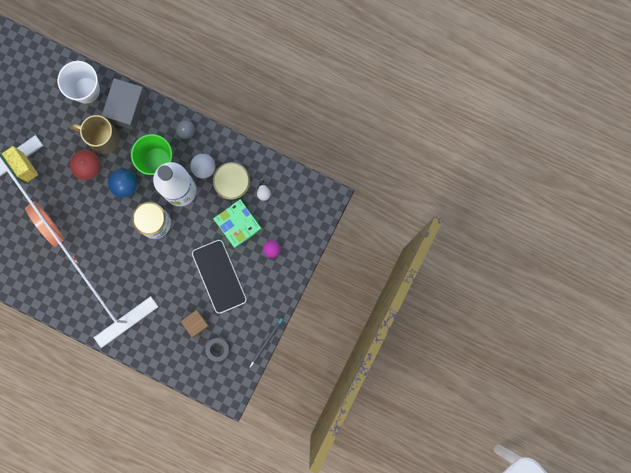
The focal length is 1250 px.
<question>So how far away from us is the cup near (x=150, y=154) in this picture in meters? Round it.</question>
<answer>2.9</answer>
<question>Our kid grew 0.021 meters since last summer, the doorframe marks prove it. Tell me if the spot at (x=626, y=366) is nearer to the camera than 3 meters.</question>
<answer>No.</answer>
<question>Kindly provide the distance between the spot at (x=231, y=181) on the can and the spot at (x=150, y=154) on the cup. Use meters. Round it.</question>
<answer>0.2</answer>
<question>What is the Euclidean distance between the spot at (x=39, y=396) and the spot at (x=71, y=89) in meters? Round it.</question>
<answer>1.2</answer>
